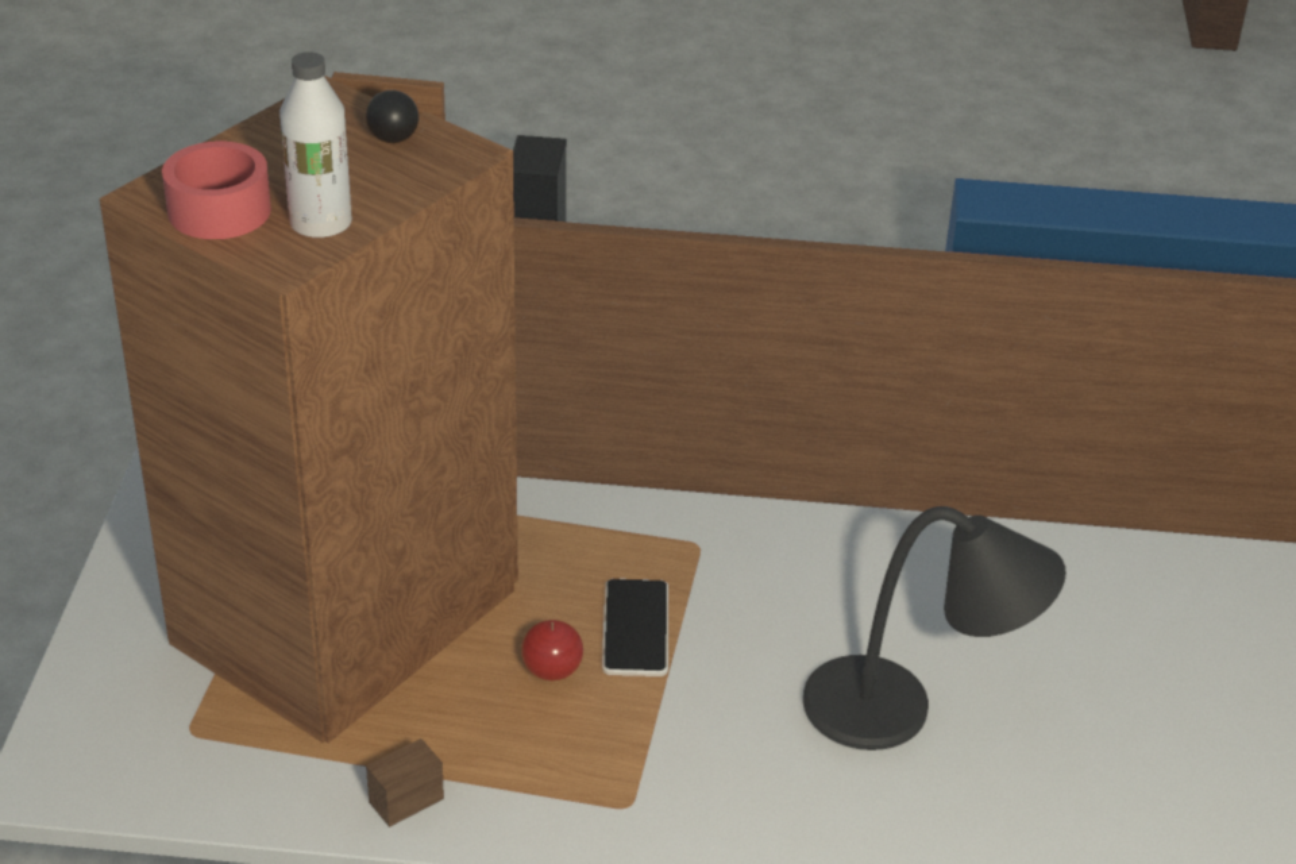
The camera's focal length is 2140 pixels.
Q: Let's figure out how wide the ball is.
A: around 0.05 metres
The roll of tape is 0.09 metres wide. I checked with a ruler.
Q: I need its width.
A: 0.09 metres
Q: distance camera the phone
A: around 2.35 metres
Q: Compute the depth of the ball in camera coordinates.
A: around 2.02 metres
